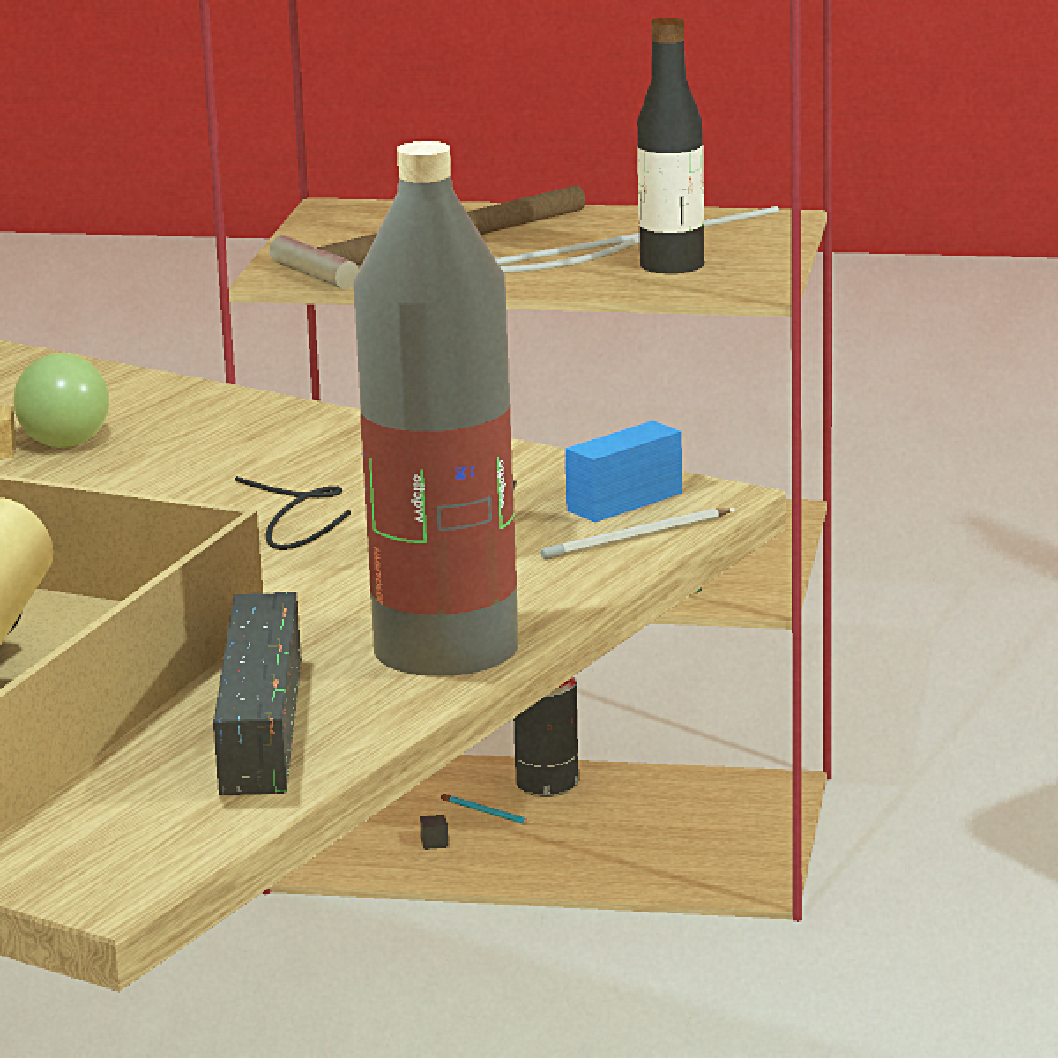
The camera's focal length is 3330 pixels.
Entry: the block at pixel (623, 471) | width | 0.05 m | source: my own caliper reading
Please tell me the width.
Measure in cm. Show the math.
Real size = 5.0 cm (from the question)
So the width is 5.0 cm.
